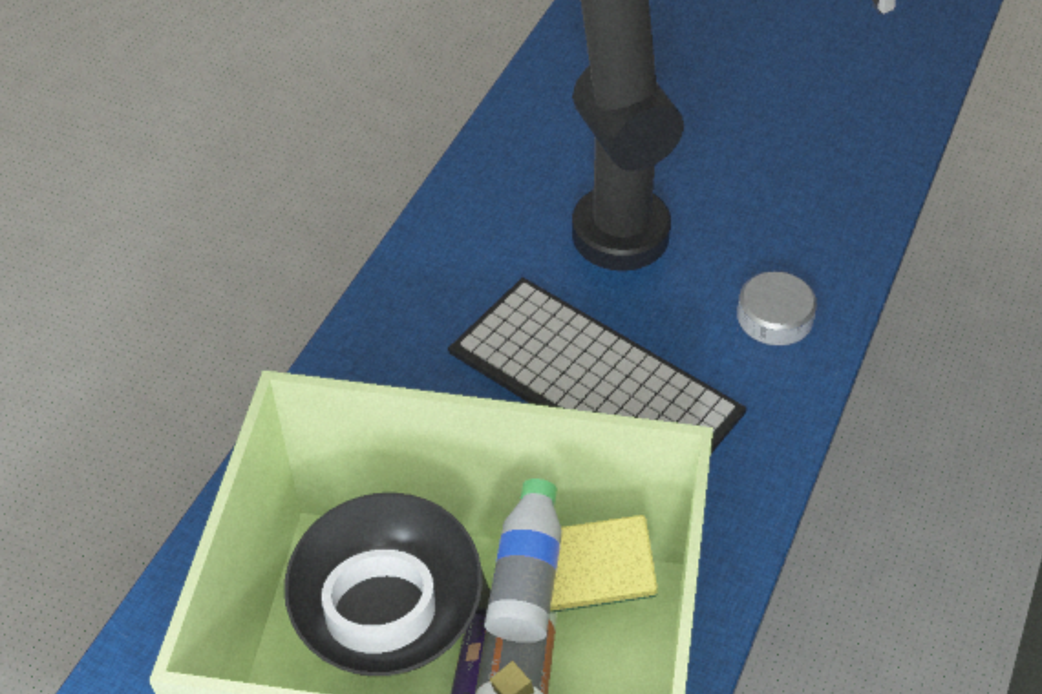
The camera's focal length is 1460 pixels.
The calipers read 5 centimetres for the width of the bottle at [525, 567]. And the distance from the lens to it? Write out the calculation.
Actual span = 5.0 cm, as given
Endpoints: (499, 555), (556, 565)
Span in pixels = √((556 - 499)² + (565 - 555)²) = 58 px
Distance = focal length · actual span / span in pixels = 1460 · 5.0 / 58 = 125.9 cm
